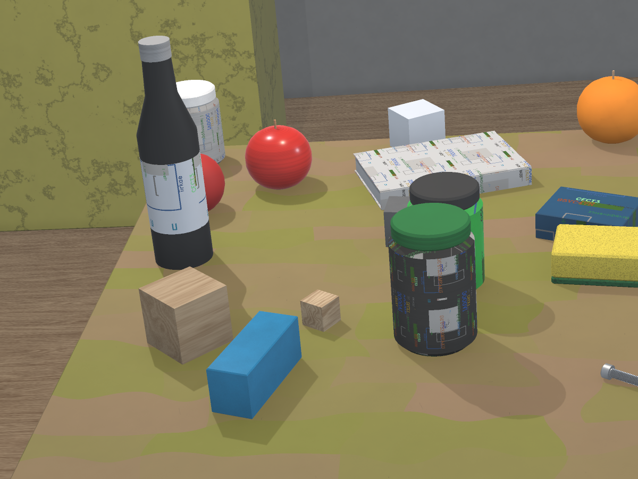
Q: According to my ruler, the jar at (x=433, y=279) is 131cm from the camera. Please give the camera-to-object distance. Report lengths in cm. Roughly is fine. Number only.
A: 131
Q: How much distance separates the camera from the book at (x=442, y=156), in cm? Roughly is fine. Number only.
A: 180
